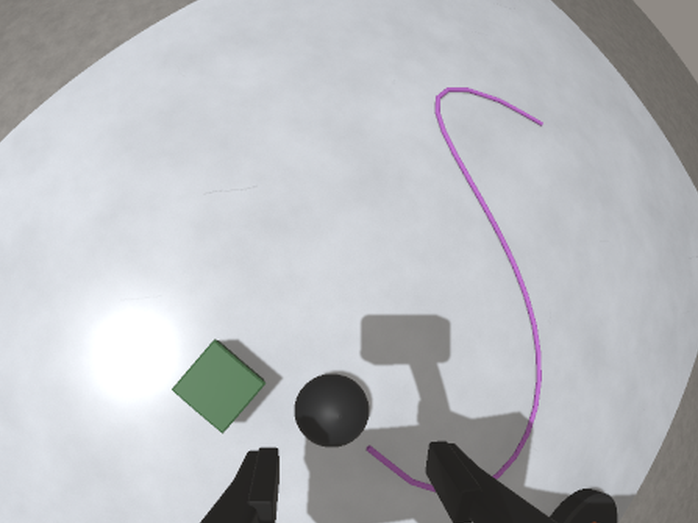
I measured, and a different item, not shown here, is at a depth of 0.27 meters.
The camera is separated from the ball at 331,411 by 0.176 meters.
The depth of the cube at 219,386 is 0.17 meters.
